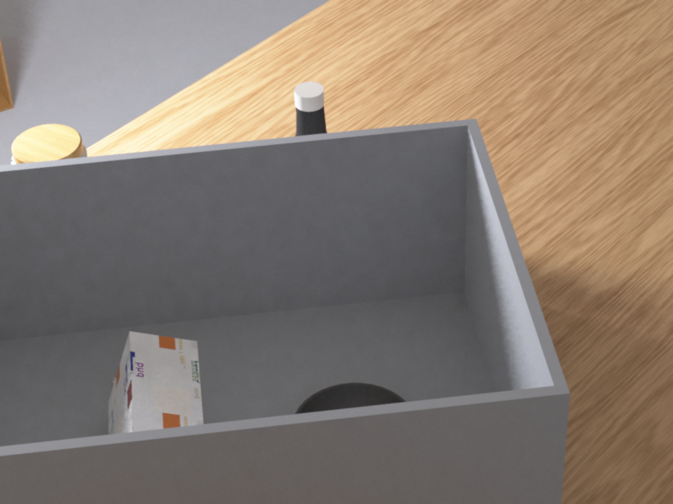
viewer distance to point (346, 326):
1.7 m.
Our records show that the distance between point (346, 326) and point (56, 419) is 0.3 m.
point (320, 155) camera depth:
1.5 m.
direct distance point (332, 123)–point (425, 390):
0.5 m.
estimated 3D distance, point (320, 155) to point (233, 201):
0.1 m.
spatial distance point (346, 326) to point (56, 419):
0.3 m.
